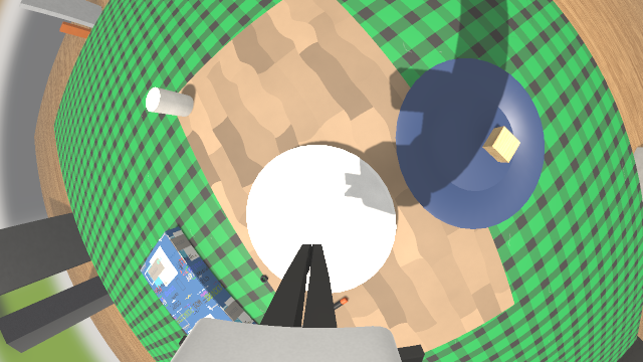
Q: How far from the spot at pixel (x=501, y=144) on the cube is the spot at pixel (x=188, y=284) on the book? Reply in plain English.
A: It's about 44.9 centimetres.
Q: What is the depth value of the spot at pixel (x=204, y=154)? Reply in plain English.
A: 31 centimetres from the camera.
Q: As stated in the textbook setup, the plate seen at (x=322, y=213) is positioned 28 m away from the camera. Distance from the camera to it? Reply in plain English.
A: About 27.5 centimetres, going by the photo. Is 28 m a typo?
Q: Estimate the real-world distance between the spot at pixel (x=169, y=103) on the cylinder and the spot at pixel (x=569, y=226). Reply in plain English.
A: Estimated: 56.9 centimetres.
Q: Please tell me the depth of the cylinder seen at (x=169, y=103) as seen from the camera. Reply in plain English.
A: It's 26.1 centimetres away.
